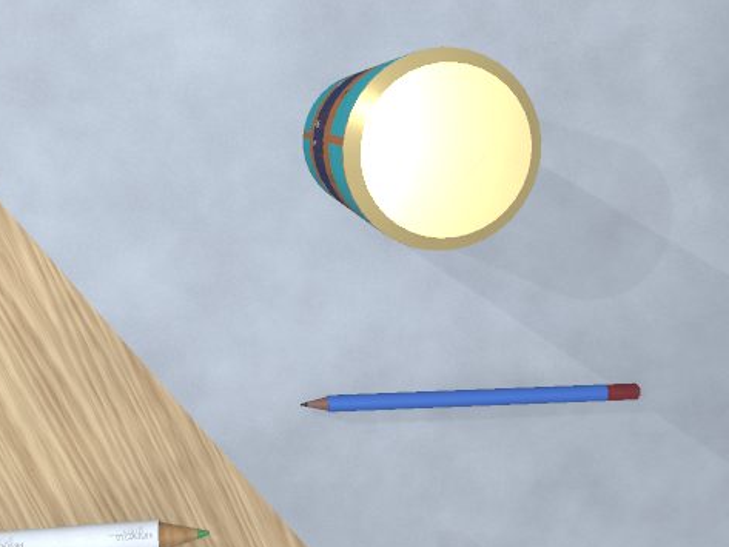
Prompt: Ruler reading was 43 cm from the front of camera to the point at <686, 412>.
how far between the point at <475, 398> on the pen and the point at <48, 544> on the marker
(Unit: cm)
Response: 20 cm

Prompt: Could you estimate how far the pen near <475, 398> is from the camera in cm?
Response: 40.5 cm

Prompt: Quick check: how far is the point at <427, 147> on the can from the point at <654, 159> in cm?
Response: 19.3 cm

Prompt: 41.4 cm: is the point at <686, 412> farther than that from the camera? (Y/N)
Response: Y

